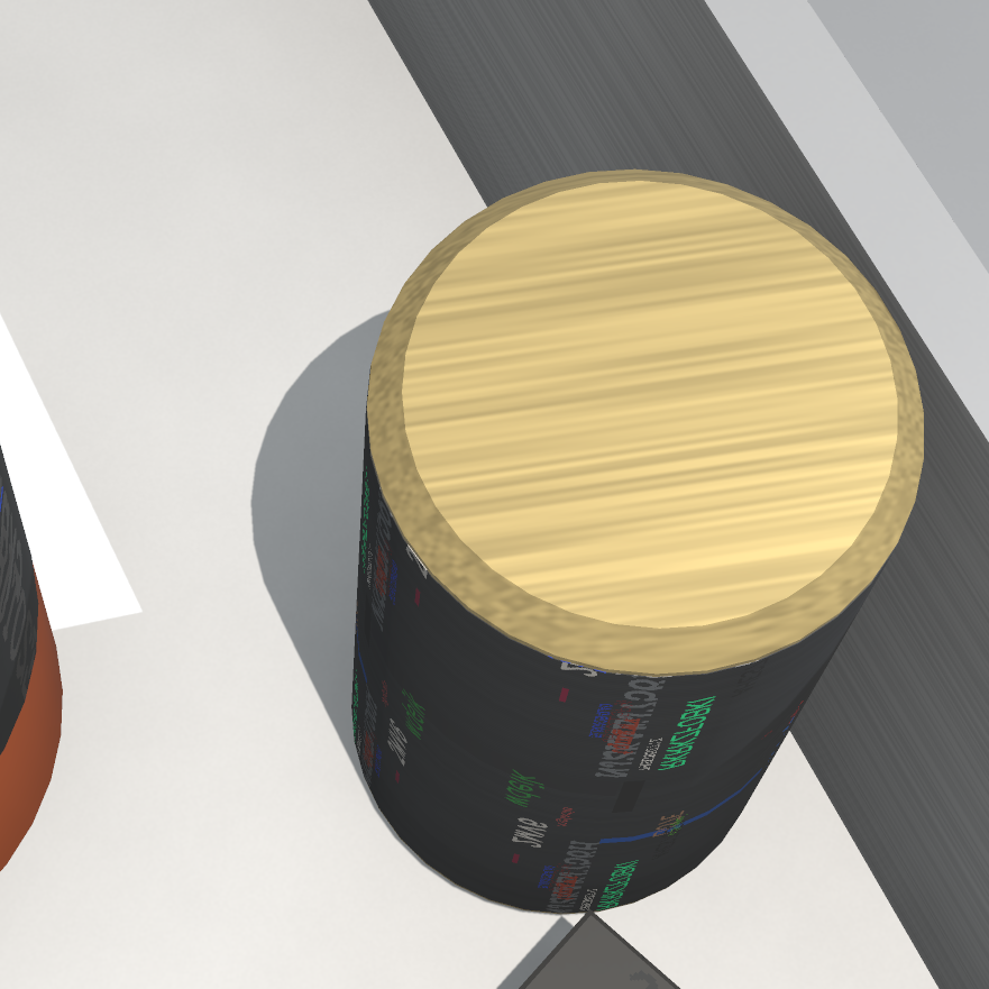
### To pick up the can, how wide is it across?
6.6 cm

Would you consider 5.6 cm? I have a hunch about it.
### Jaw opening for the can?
6.6 cm

